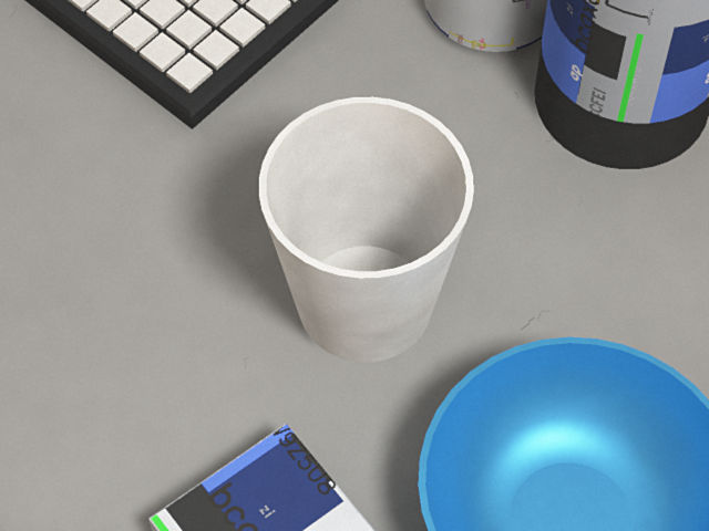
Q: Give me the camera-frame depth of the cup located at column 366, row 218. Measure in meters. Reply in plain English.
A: 0.806 m.
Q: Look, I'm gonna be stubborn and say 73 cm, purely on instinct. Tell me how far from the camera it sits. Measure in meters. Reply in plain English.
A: It's about 0.806 m away.
